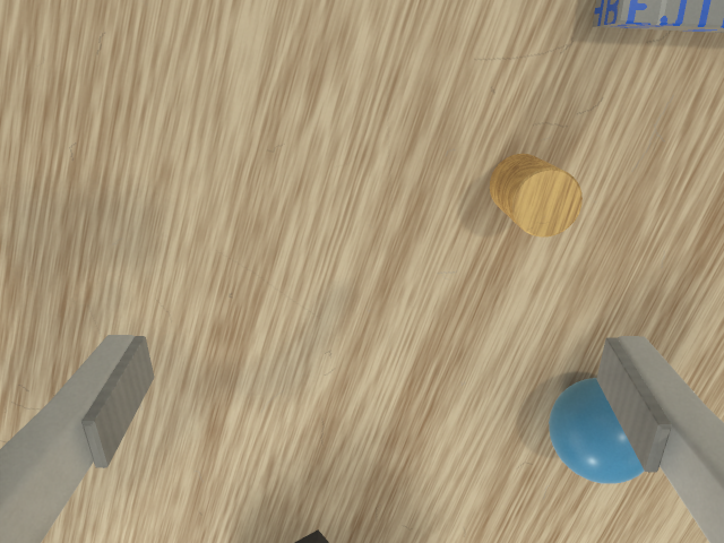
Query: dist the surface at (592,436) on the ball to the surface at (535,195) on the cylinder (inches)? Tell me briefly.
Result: About 3.9 in apart.
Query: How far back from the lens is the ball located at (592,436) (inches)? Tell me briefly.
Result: 9 in from the camera.
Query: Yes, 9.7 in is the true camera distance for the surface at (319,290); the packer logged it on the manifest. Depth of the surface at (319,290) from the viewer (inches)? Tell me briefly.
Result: According to the information above, 9.7 in.
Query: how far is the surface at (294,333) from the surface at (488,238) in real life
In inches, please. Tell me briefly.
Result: Straight line: 3.6 in.
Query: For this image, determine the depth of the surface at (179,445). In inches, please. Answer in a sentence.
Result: That's 10.6 in.
